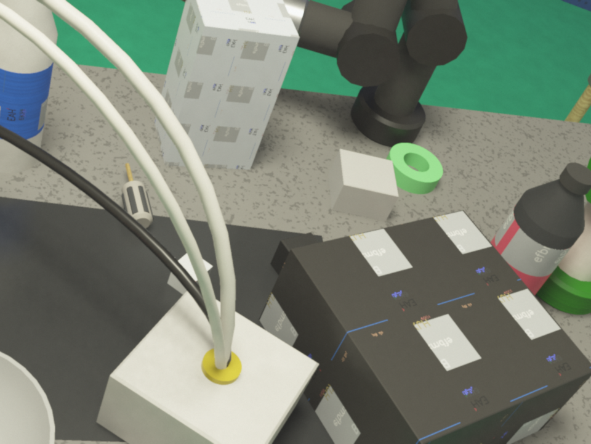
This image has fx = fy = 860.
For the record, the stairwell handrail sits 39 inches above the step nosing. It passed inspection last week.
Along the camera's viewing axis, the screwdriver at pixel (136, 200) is 31.3 inches out.
